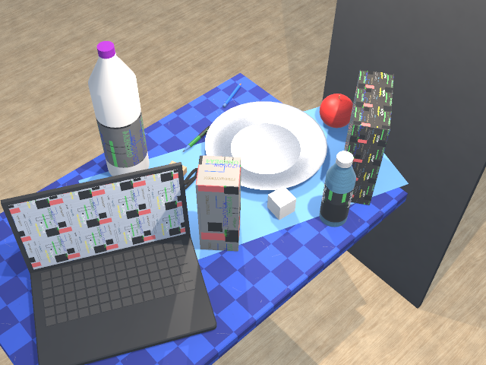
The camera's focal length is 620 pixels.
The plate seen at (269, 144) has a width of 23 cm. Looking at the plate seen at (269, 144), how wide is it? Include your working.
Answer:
Actual span ~ 23.0 cm (from the question)
Answer: 23.0 cm
